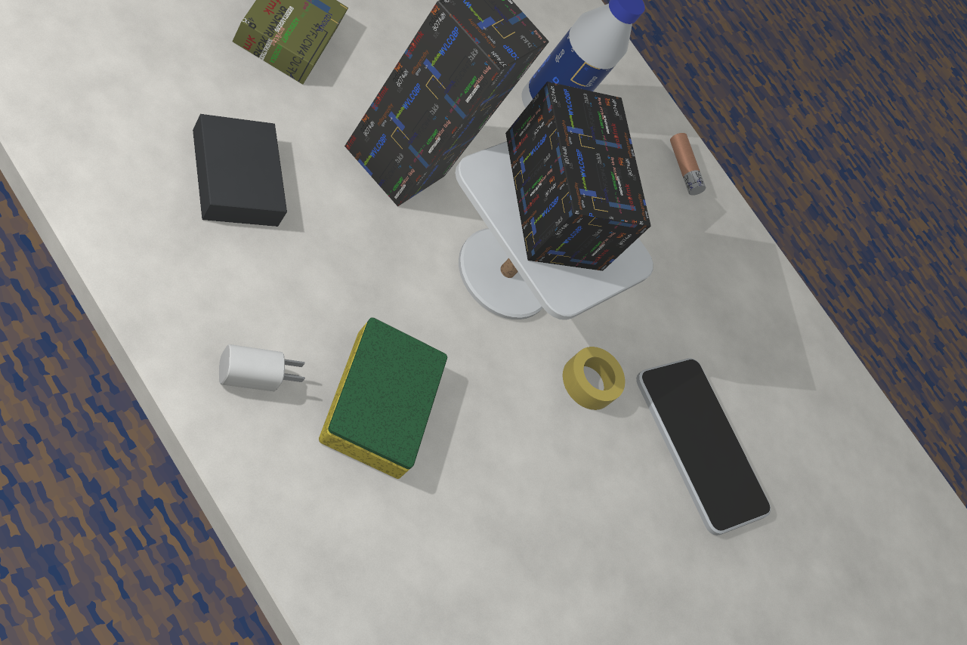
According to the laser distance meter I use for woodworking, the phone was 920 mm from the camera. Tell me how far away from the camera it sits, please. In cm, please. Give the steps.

Distance = 92.0 cm (given)
So the depth is 92.0 cm.
